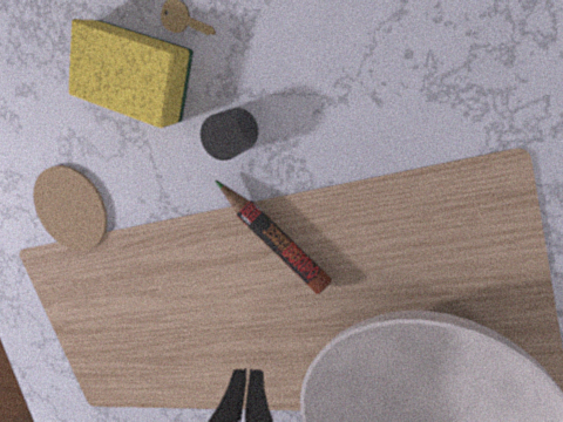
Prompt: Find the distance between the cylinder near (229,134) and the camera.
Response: 33.8 centimeters

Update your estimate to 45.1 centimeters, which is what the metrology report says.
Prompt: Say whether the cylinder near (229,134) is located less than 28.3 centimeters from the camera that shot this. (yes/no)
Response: No

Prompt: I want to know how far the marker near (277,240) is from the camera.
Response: 49.2 centimeters

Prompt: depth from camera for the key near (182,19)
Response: 46.5 centimeters

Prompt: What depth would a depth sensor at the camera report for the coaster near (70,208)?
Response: 60 centimeters

